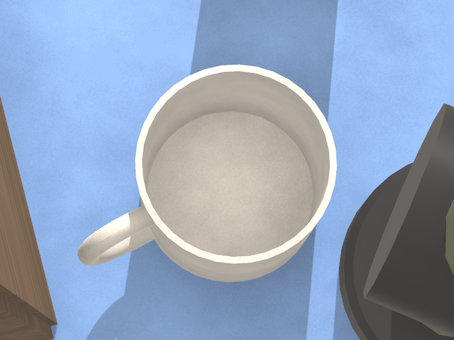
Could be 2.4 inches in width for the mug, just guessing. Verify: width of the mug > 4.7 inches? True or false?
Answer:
false
